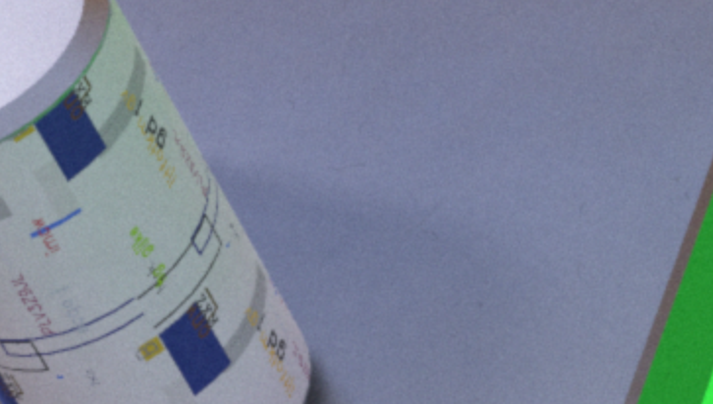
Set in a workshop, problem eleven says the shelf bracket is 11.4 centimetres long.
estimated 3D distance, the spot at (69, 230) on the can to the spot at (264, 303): 6.6 centimetres.
